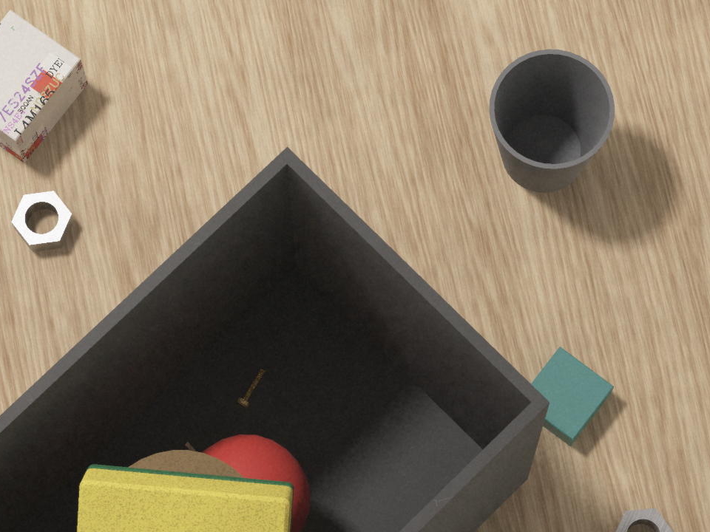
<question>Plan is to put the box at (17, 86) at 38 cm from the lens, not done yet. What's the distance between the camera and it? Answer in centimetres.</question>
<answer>~177 cm.</answer>
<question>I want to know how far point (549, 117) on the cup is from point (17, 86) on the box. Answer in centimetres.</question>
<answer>~33 cm.</answer>
